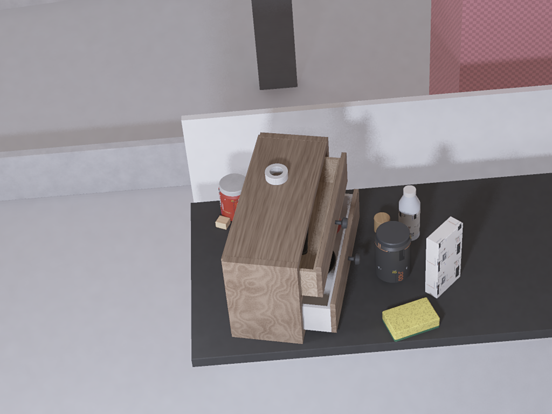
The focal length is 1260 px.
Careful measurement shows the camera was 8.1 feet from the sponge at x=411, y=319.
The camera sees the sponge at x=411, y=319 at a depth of 8.1 feet.
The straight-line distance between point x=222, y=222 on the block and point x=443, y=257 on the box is 1.7 feet.
